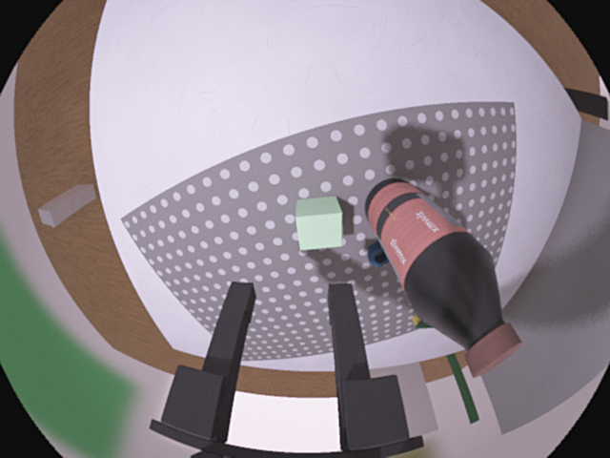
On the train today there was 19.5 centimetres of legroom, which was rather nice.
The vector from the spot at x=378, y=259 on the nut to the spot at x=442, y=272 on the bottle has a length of 14.8 centimetres.
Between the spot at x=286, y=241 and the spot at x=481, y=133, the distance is 26.4 centimetres.
